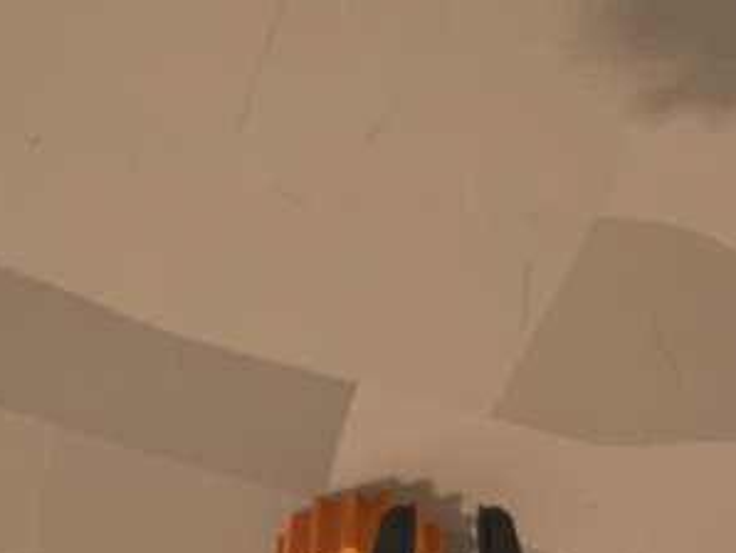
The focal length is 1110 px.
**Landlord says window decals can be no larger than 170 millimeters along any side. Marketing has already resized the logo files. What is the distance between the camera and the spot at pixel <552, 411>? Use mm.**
232 millimeters

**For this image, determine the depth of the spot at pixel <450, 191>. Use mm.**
207 millimeters

